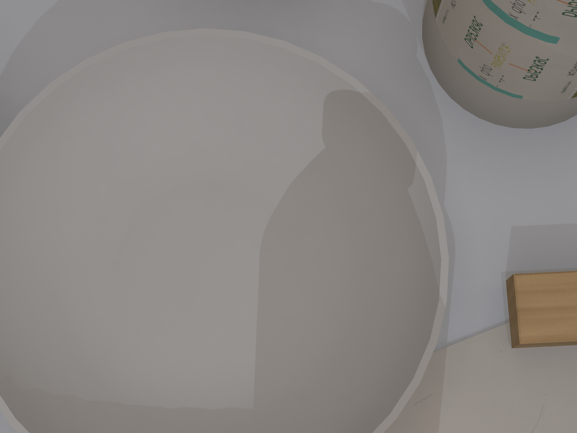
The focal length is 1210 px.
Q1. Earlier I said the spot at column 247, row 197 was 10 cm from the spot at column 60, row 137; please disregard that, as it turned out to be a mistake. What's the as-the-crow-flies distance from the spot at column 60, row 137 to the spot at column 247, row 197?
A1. It comes to 8.2 cm.

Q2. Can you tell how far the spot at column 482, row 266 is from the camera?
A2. The camera is 51.3 cm from the spot at column 482, row 266.

